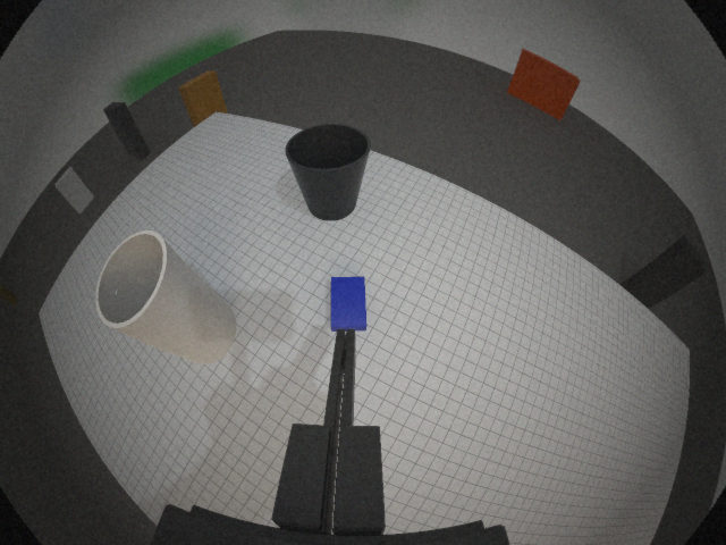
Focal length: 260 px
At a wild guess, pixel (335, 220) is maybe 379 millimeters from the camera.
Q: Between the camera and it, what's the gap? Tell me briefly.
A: The camera is separated from pixel (335, 220) by 281 millimeters.
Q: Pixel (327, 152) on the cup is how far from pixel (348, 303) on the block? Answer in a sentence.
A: The 3D distance between pixel (348, 303) on the block and pixel (327, 152) on the cup comes to 166 millimeters.
